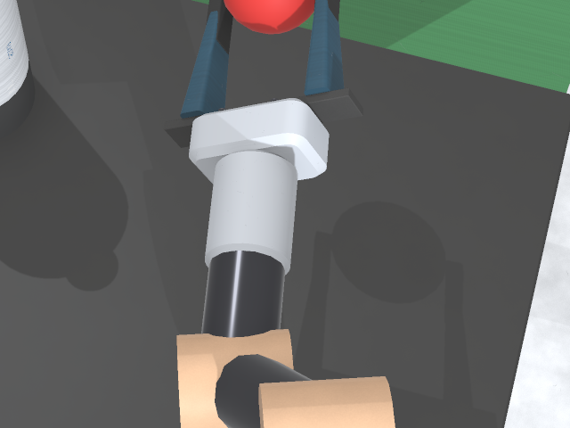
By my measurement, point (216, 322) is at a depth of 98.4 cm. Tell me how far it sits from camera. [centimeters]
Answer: 98.4 cm
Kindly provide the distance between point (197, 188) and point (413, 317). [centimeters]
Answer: About 22.6 cm
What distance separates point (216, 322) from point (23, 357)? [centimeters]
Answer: About 31.5 cm
